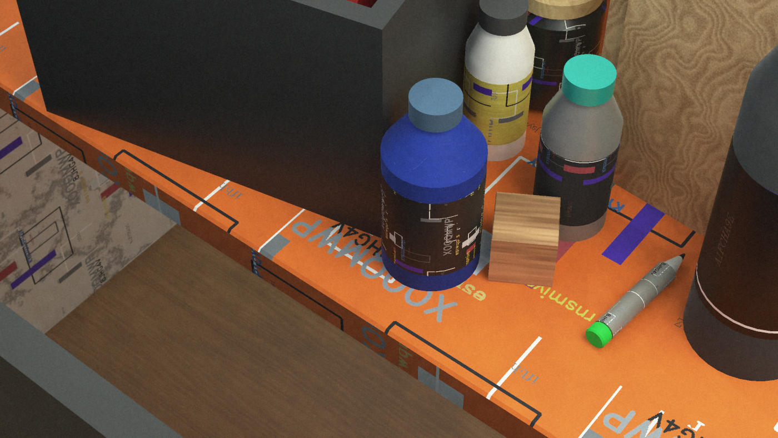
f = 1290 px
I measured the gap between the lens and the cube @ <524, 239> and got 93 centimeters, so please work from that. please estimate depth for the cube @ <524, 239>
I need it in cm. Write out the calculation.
Depth ~ 93.0 cm (from the question)
Answer: 93.0 cm
